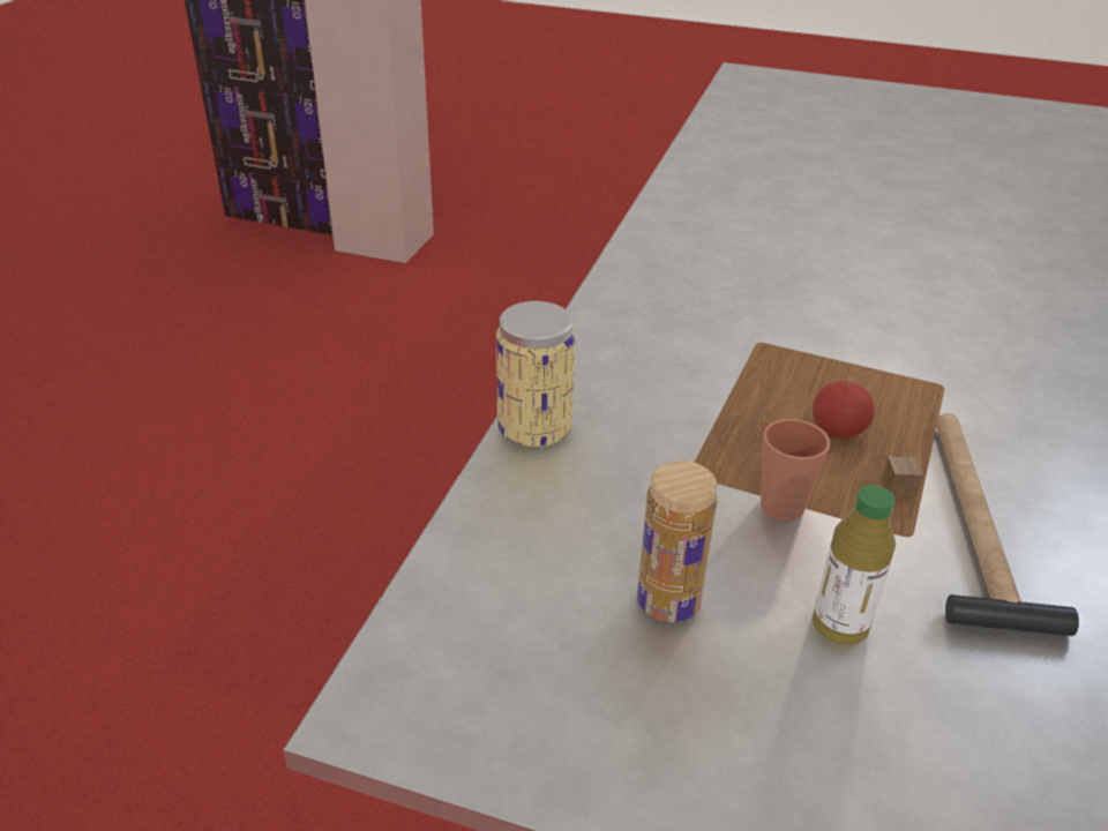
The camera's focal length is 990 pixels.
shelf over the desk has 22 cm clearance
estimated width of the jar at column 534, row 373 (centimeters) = 8
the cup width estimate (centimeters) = 6
